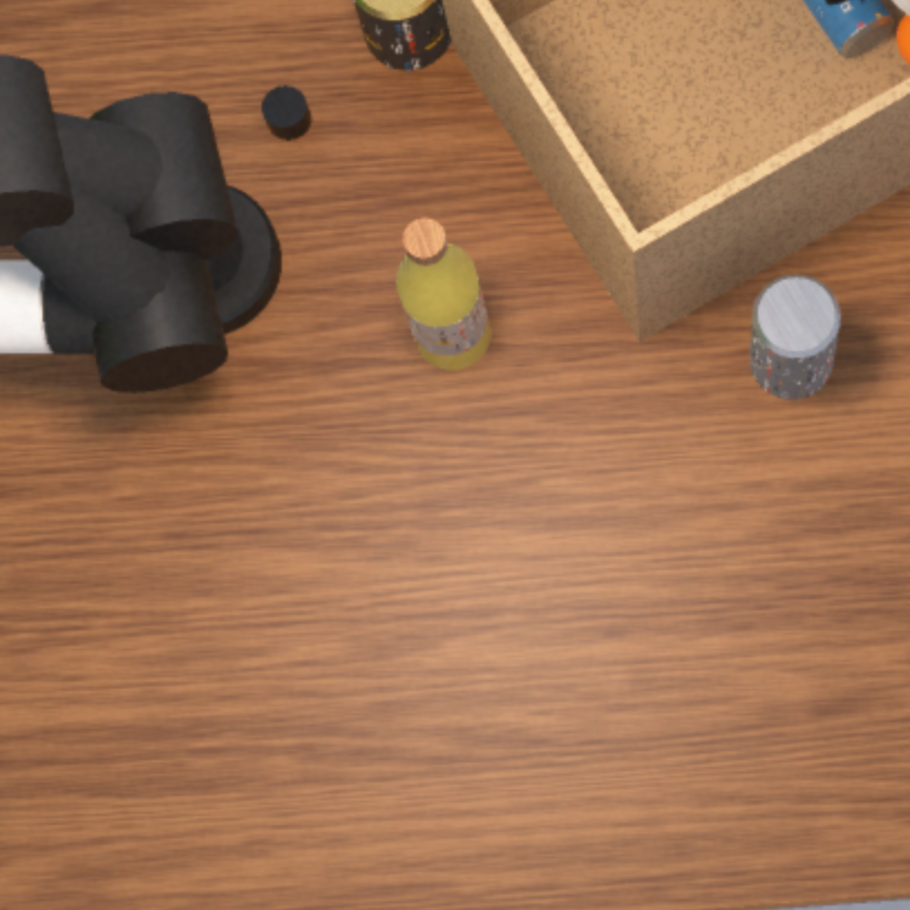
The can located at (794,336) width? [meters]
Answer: 0.06
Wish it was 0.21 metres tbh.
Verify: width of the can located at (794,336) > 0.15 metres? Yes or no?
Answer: no
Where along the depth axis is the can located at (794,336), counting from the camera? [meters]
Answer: 1.95
